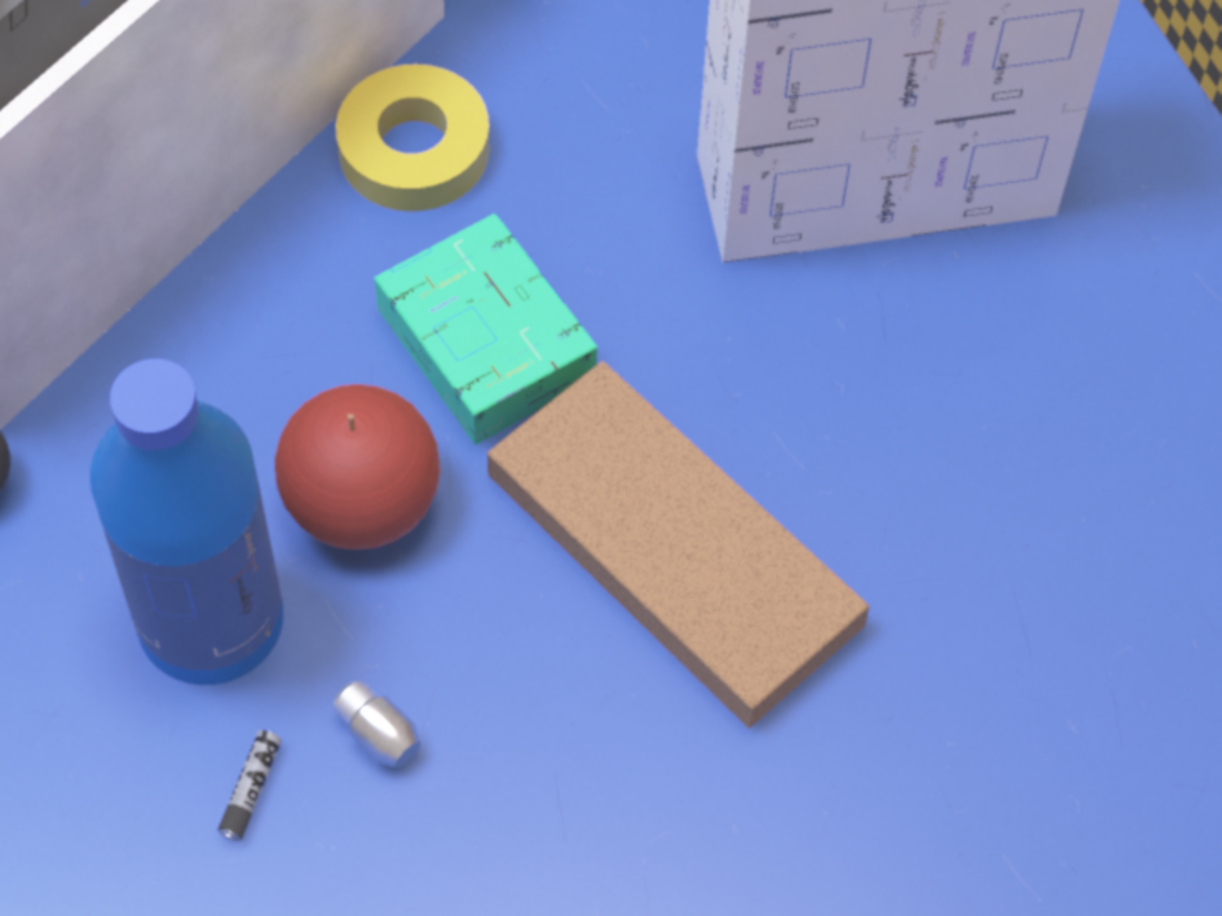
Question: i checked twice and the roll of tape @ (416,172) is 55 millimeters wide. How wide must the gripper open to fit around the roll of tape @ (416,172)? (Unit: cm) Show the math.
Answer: Actual size ≈ 5.5 cm (your figure)
No estimate is needed, so the answer is 5.5 cm.
